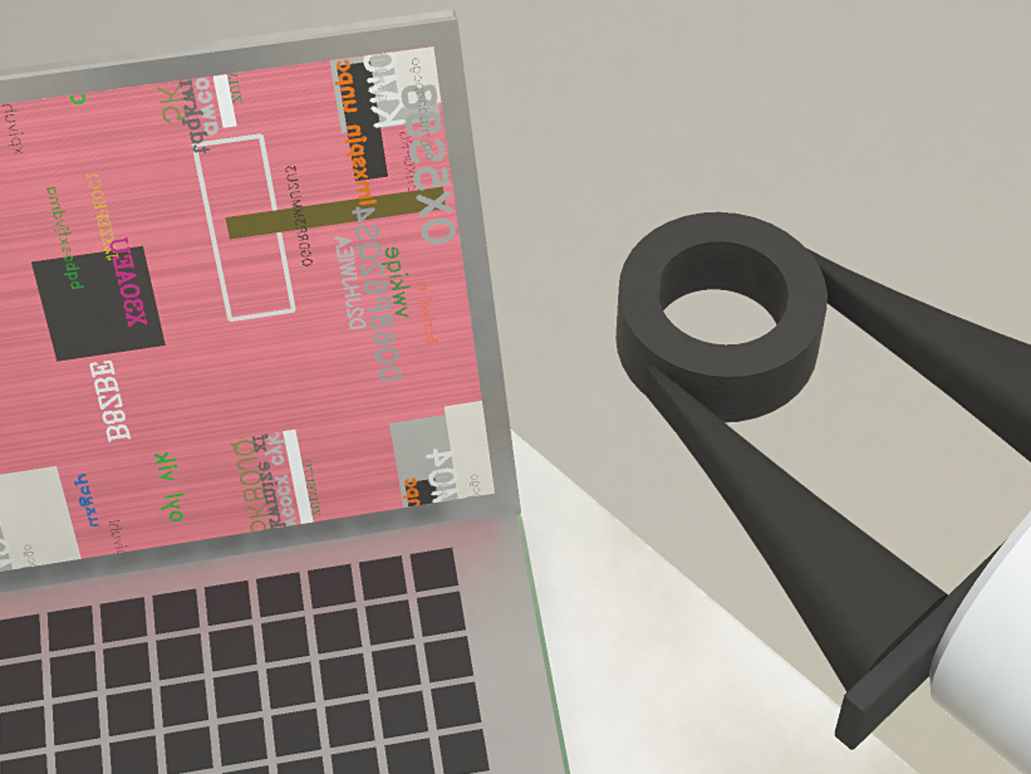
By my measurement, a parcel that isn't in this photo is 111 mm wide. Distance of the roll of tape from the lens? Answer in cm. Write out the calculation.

Real size ≈ 5.0 cm
Edge pixels: (618, 296), (822, 334)
Size in pixels = √((822 - 618)² + (334 - 296)²) = 208 px
Focal length ≈ 2180 px
Distance from the camera = focal length · real size / size in pixels = 2180 · 5.0 / 208 = 52.4 cm
